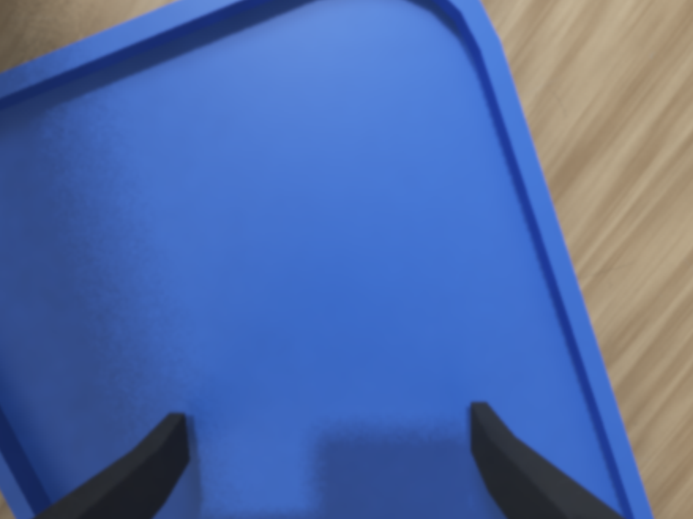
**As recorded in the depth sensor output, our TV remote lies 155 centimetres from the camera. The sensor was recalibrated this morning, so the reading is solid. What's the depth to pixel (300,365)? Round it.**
Roughly 14 centimetres.

